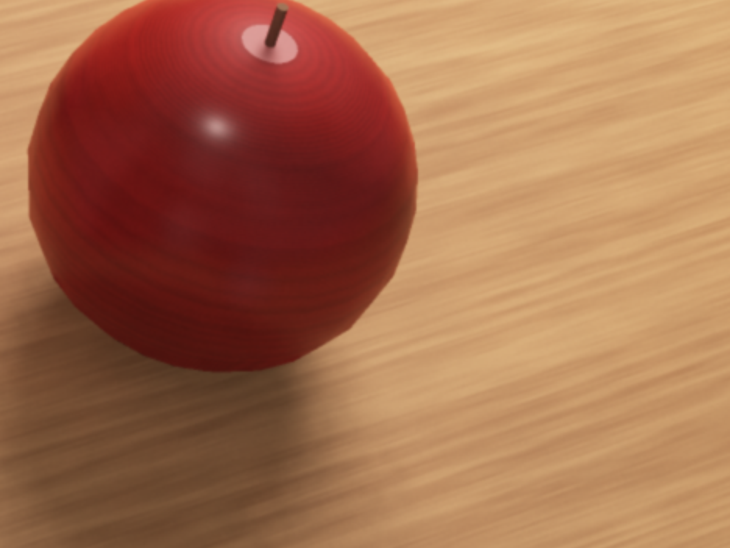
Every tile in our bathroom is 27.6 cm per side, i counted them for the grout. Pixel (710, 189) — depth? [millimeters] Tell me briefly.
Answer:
The camera is separated from pixel (710, 189) by 1010 mm.
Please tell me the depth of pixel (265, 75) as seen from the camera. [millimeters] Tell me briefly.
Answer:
The depth of pixel (265, 75) is 868 mm.
